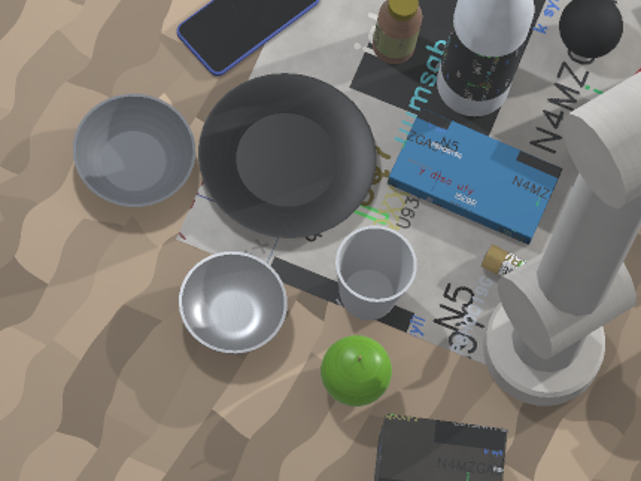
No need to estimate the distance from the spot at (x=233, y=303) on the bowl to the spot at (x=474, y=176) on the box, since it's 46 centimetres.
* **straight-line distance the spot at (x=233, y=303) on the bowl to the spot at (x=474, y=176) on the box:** 46 centimetres.
